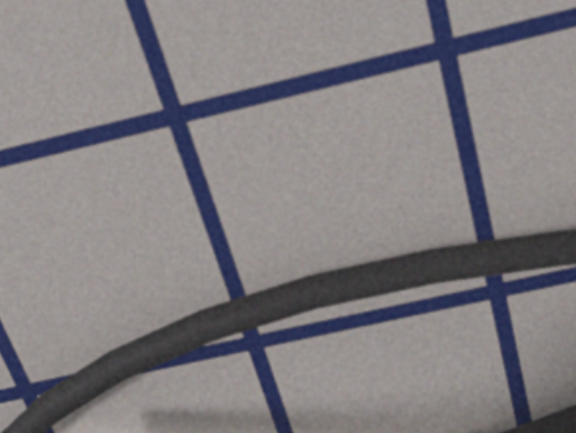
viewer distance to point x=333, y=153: 0.11 meters
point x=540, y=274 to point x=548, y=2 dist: 0.038 meters
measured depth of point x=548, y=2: 0.099 meters
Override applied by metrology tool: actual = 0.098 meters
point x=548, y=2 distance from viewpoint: 0.098 meters
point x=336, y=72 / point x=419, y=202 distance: 0.021 meters
